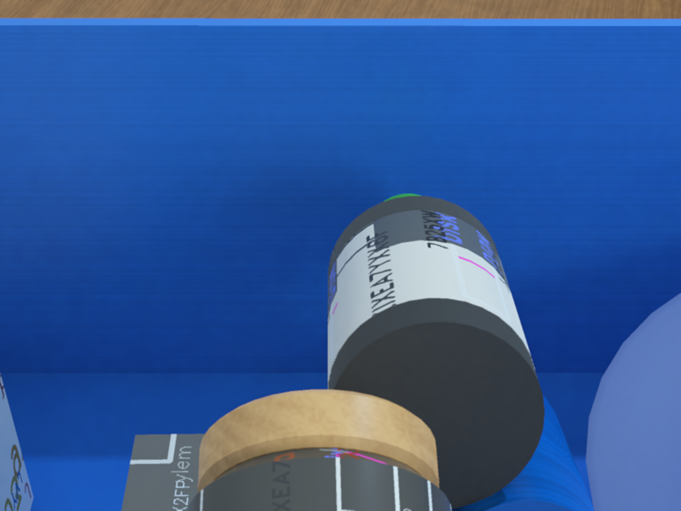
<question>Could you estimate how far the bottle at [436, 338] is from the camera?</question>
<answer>34.1 cm</answer>
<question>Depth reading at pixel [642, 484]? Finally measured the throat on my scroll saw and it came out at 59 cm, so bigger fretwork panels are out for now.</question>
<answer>40.9 cm</answer>
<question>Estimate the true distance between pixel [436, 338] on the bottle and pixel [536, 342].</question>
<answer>22.5 cm</answer>
